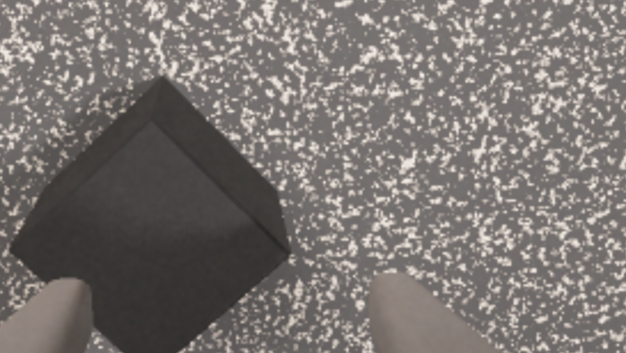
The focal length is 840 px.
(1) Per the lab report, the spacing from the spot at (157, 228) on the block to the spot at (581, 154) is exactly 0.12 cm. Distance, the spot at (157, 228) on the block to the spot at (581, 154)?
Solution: 0.12 cm can't be right. It looks like about 0.117 m.
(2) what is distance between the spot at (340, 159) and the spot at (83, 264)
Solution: Close to 0.075 m.
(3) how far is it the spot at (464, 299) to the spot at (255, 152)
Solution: approx 0.072 m
